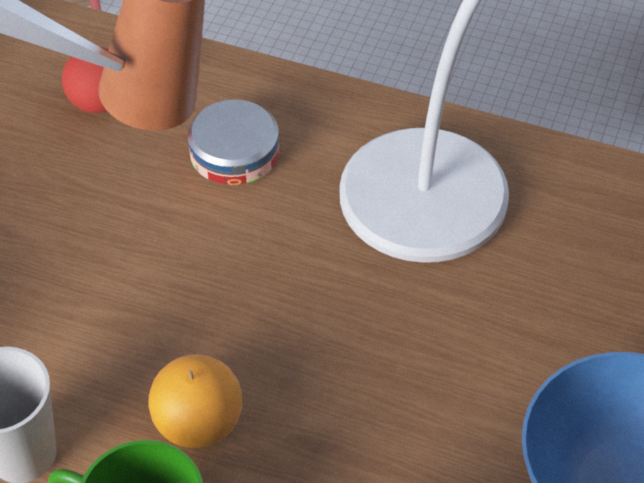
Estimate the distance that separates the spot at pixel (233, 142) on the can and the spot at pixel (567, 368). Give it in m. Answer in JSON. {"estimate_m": 0.382}
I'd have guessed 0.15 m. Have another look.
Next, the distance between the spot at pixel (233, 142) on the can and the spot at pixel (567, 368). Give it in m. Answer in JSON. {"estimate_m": 0.382}
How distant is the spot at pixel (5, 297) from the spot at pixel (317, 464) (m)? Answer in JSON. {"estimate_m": 0.32}
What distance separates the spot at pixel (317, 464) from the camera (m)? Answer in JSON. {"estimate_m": 1.044}
